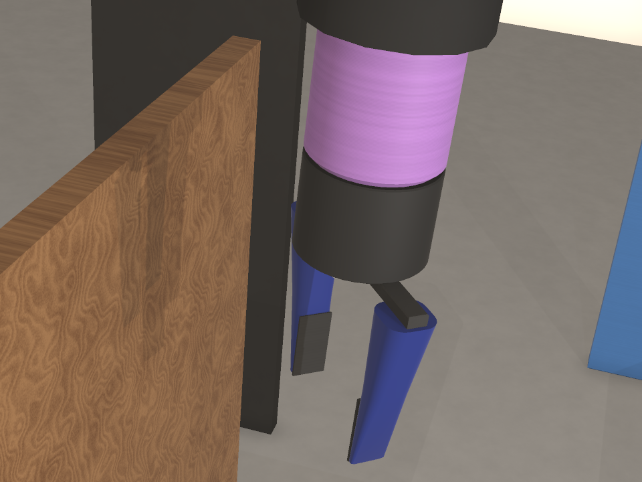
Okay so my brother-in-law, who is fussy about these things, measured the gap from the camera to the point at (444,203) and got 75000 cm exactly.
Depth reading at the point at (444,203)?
About 288.3 cm, going by the photo. Is 75000 cm a typo?
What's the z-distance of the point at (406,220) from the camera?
About 43.7 cm.
